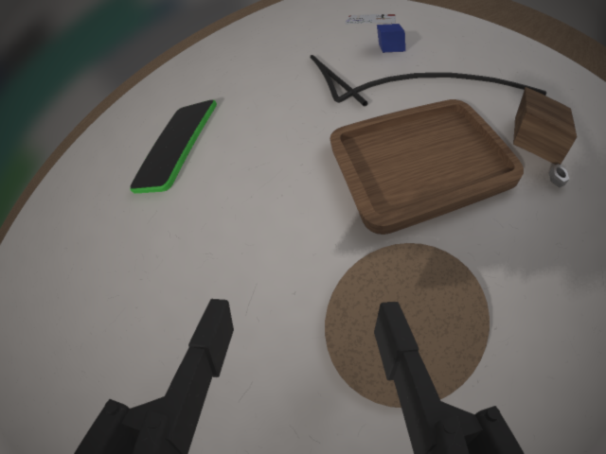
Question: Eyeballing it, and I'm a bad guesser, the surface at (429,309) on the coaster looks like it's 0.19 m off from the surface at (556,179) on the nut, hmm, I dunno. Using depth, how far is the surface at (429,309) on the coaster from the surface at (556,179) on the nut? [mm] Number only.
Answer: 153

